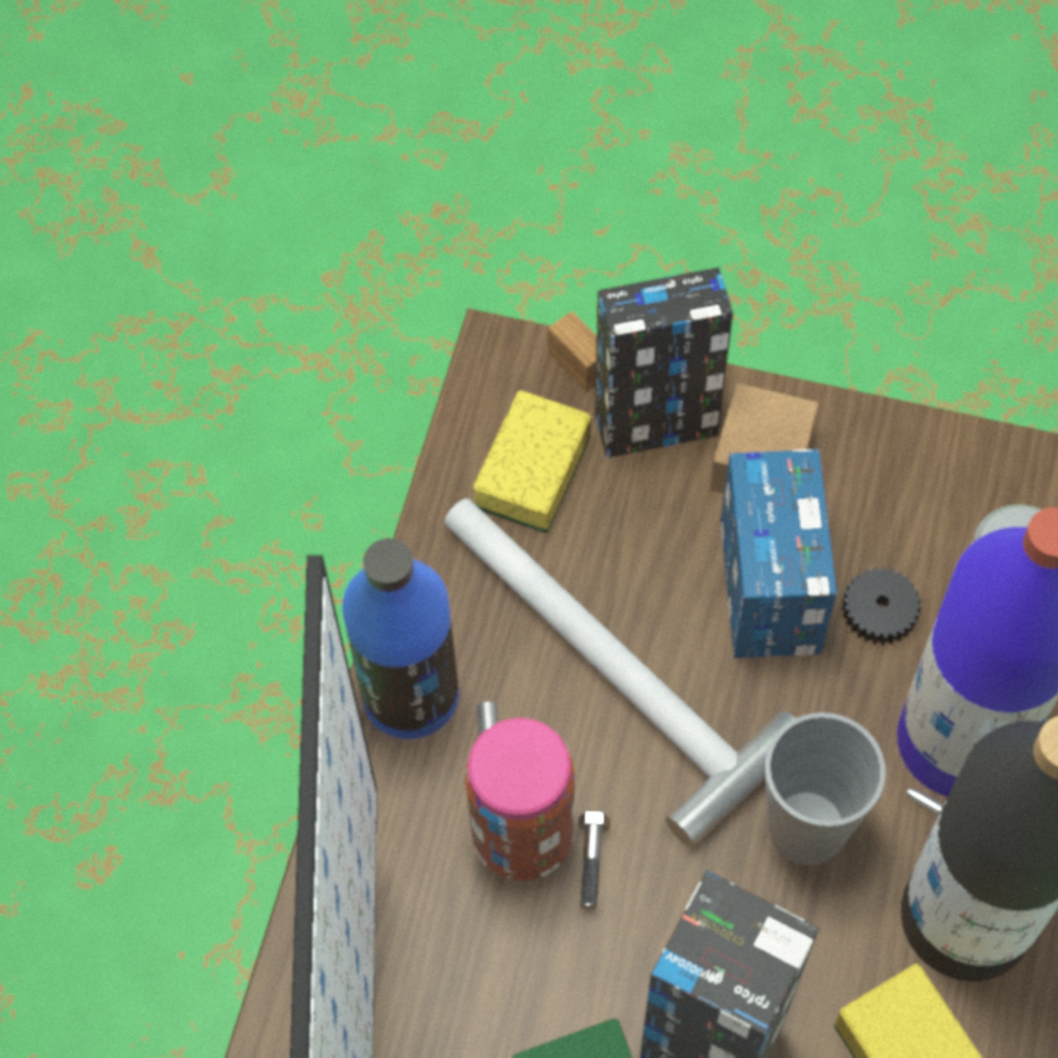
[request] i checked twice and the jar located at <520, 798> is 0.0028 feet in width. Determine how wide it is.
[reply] It looks closer to 0.2 feet, so I'd double-check that 0.0028 feet.
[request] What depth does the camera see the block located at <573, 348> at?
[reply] 5 feet
